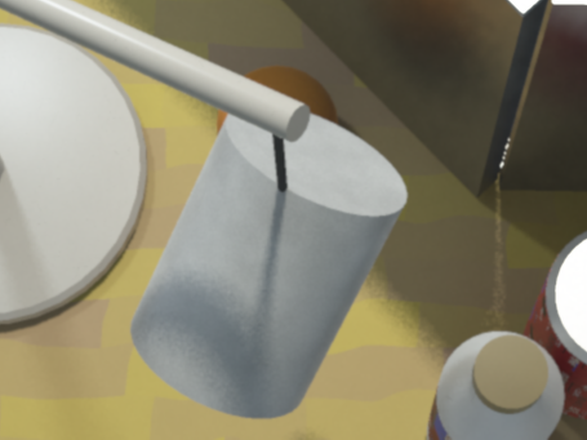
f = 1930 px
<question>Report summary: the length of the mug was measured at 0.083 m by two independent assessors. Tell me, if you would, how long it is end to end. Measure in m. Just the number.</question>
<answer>0.083</answer>
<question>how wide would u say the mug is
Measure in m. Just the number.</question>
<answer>0.05</answer>
